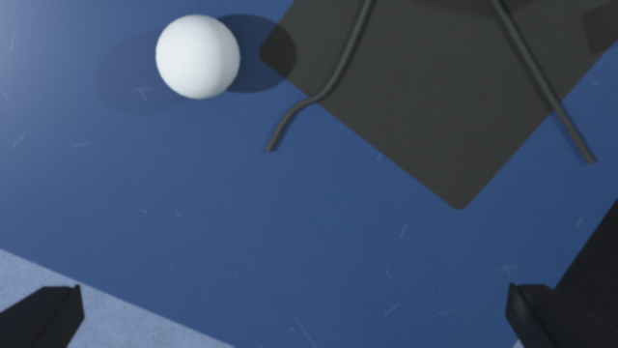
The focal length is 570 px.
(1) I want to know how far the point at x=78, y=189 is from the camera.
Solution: 44.6 centimetres
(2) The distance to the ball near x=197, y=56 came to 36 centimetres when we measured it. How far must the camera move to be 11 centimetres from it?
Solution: 25 centimetres
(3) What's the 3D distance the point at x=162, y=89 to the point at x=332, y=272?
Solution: 19.9 centimetres
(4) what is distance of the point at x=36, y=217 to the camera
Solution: 44.7 centimetres
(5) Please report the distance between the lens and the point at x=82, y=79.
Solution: 41.7 centimetres
